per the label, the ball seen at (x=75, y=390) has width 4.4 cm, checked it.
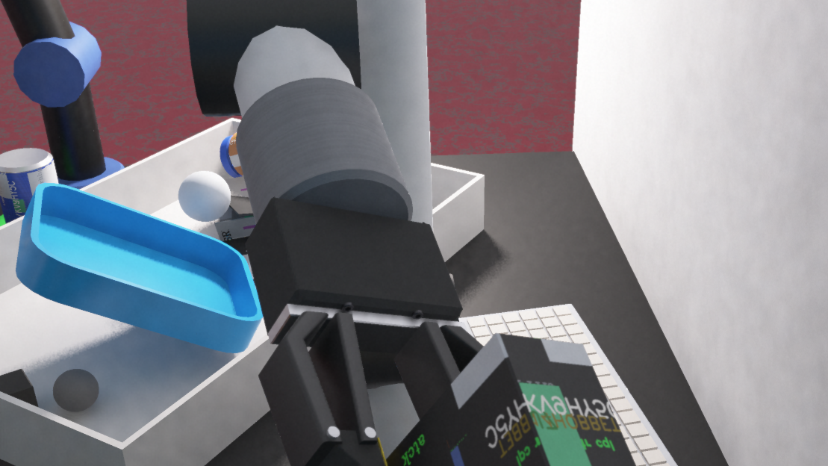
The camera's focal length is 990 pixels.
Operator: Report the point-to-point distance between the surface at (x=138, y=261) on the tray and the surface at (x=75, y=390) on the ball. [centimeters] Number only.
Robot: 19.5
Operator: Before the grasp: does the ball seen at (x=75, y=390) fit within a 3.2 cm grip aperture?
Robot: No.
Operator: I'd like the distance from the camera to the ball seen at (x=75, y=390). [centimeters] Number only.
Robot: 102.3
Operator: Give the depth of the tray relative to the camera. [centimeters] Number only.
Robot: 116.3
